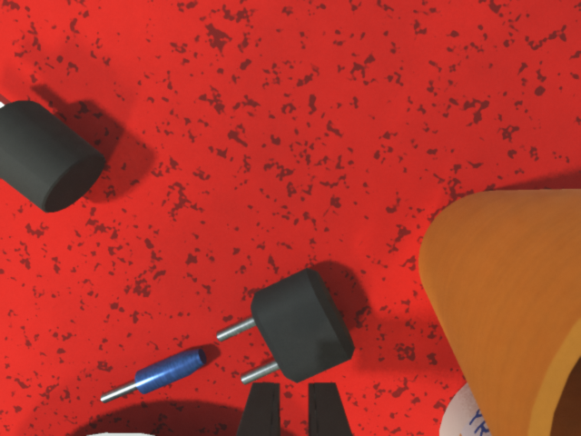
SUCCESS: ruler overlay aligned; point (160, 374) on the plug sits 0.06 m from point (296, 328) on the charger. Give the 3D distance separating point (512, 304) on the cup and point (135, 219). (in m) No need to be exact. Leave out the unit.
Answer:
0.14
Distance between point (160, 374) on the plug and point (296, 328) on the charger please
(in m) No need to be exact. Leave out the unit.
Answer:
0.06
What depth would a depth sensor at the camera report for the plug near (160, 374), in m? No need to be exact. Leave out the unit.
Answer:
0.16
